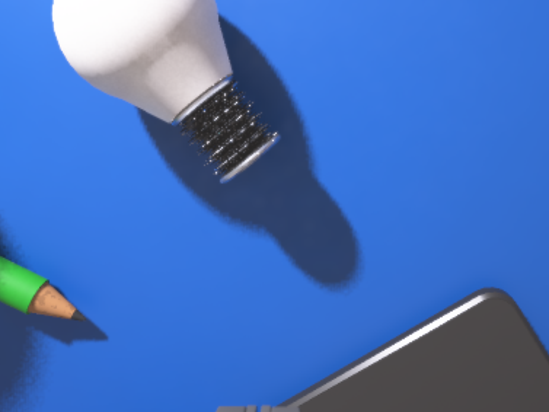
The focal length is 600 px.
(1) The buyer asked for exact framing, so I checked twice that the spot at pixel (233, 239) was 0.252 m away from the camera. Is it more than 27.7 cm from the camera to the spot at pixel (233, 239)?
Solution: no
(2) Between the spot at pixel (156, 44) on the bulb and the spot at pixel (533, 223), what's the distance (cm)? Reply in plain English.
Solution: It comes to 16.3 cm.
